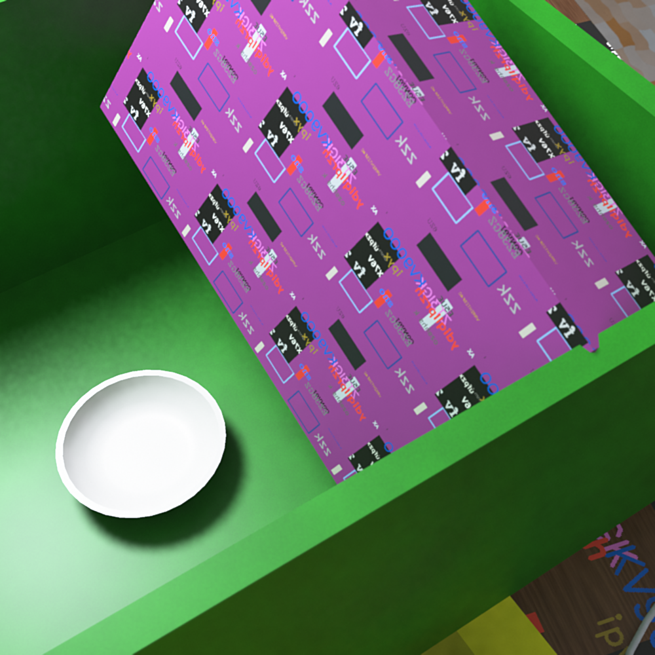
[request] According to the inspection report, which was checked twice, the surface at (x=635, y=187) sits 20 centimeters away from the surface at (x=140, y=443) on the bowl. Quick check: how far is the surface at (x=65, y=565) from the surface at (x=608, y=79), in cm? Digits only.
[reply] 24.4
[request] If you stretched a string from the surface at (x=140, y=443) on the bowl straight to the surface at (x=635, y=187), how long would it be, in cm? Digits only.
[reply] 20
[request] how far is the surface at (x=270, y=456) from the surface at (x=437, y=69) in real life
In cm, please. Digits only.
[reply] 16.8
